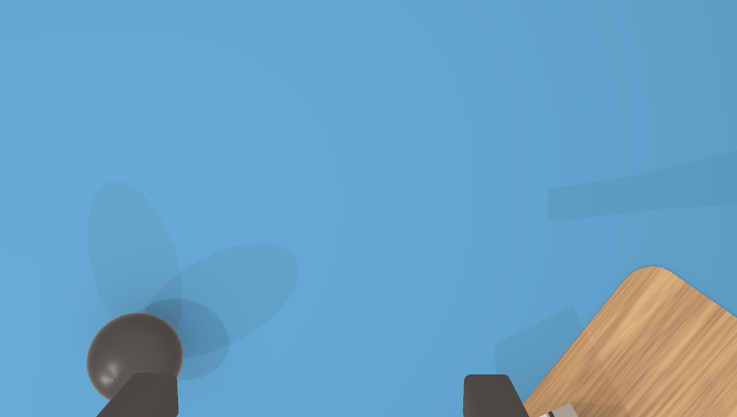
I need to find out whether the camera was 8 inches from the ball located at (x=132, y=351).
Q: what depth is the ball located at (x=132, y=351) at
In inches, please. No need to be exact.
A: Roughly 10 inches.
